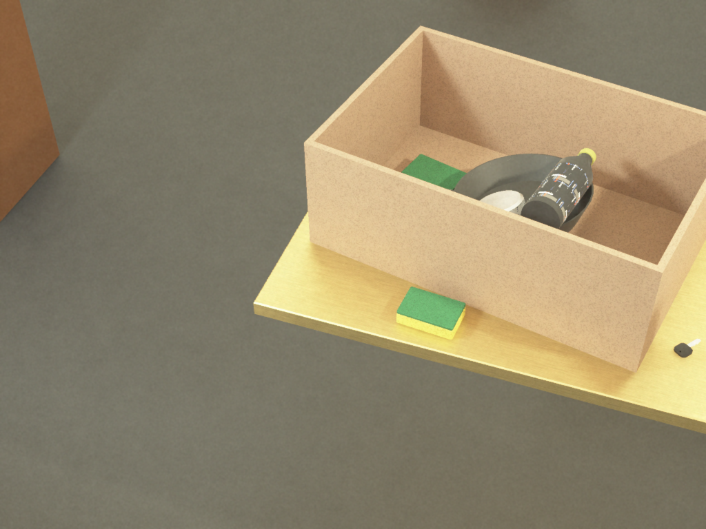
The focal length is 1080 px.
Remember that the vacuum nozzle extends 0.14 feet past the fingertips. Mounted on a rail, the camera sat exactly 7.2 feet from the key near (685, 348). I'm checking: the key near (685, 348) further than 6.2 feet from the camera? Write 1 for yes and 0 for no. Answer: 1
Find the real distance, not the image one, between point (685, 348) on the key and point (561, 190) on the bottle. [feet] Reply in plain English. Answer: 1.3 feet
